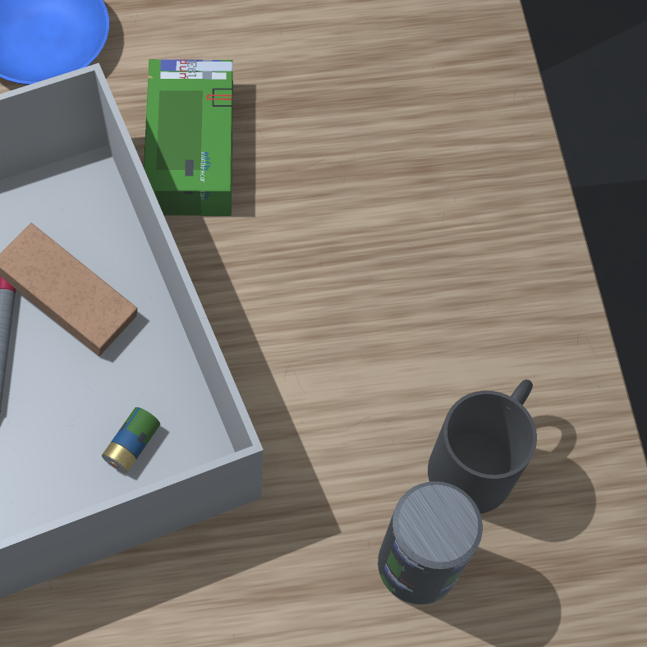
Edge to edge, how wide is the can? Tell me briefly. Roughly 2.5 inches.
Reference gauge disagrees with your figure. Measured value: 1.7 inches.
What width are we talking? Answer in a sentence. You said it's 1.7 inches.
